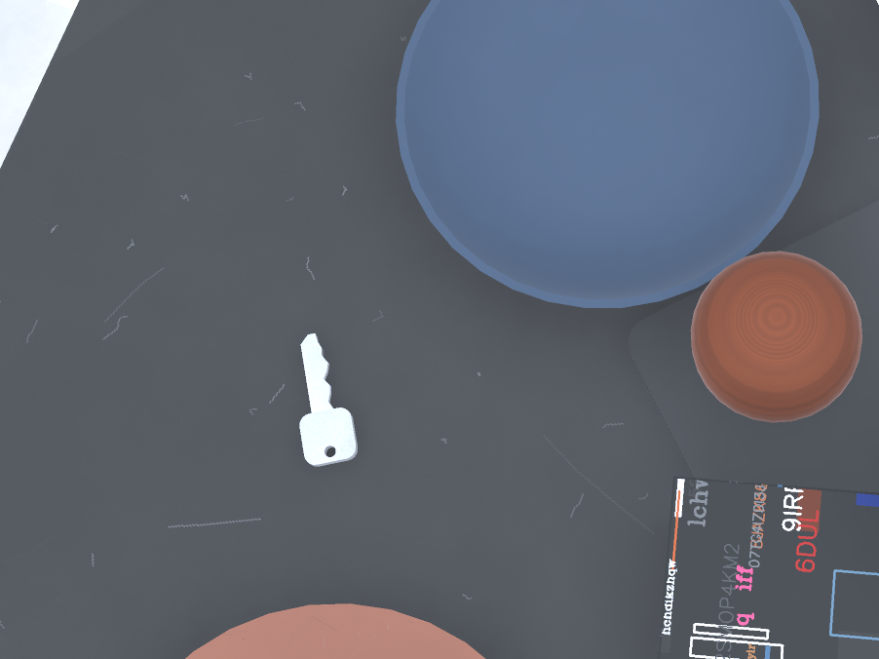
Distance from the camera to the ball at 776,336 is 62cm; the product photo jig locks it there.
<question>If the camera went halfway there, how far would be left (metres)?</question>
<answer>0.31 m.</answer>
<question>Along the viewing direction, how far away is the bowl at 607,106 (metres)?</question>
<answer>0.691 m.</answer>
